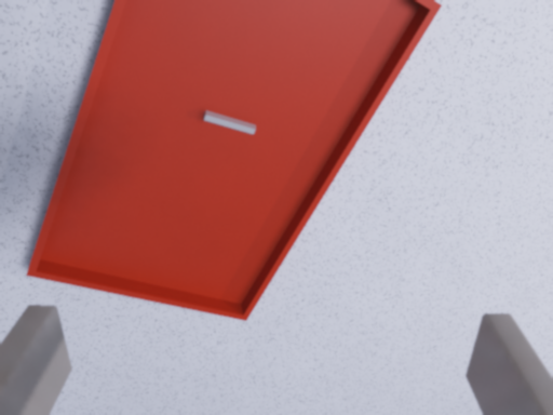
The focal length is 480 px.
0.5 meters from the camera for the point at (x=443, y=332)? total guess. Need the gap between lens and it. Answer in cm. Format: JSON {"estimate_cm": 54.5}
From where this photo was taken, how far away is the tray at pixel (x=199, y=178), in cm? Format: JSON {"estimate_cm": 36.6}
